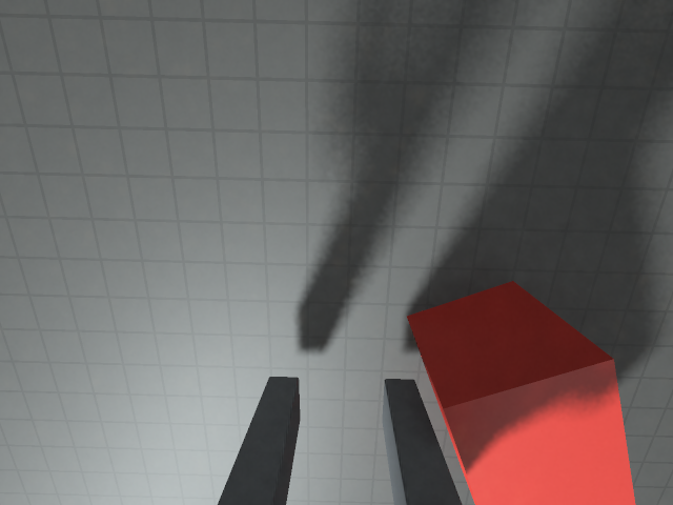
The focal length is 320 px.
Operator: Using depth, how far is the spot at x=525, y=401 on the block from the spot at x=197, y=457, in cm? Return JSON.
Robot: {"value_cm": 11.3}
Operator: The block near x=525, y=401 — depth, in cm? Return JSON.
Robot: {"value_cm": 6.4}
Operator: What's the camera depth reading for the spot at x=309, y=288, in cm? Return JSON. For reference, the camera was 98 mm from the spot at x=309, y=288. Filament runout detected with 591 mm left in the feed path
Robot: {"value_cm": 9.8}
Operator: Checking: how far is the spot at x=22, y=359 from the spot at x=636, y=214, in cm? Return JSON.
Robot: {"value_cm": 19.3}
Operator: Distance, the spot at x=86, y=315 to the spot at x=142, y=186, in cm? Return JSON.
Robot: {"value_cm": 4.7}
